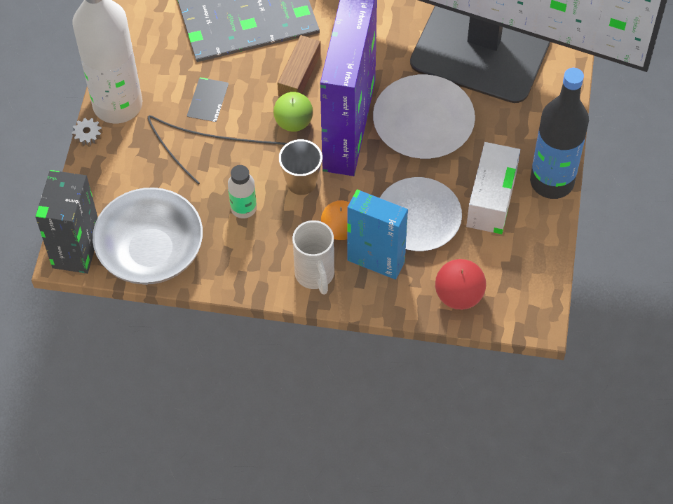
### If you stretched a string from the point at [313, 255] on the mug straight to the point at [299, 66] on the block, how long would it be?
0.43 m

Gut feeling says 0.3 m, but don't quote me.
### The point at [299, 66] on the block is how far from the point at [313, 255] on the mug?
0.43 m

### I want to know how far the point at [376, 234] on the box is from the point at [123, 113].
0.54 m

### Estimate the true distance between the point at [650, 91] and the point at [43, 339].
1.56 m

